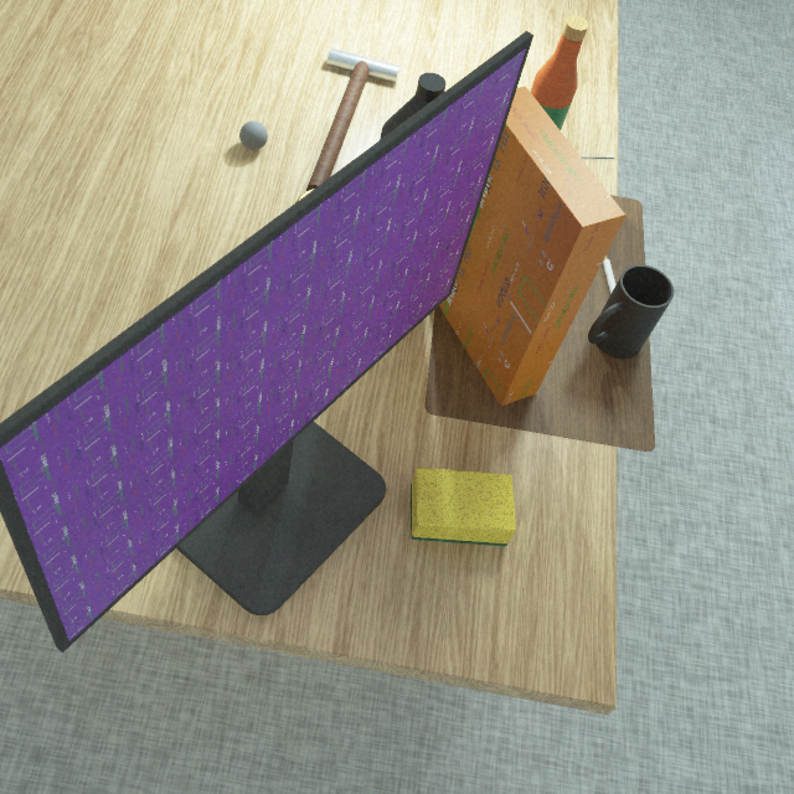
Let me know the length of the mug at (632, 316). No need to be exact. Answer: approximately 12 cm
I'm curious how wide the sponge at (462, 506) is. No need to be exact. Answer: approximately 8 cm
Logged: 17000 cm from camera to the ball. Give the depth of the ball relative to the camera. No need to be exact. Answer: 17000 cm can't be right. It looks like about 135 cm.
